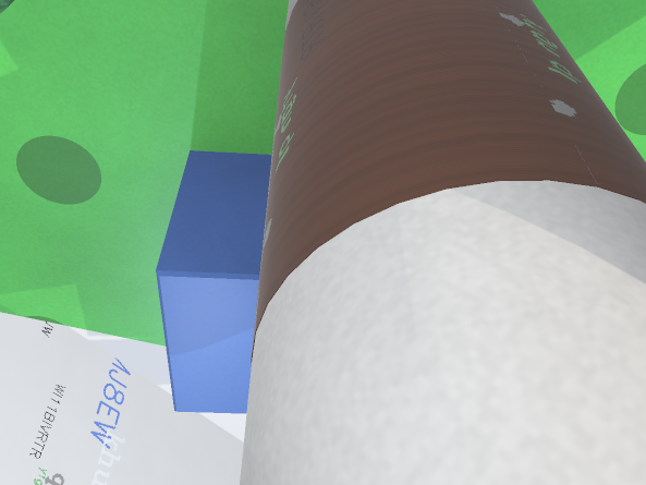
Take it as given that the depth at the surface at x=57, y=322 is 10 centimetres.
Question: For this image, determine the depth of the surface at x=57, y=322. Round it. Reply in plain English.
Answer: The distance from the camera to the surface at x=57, y=322 is 10 centimetres.

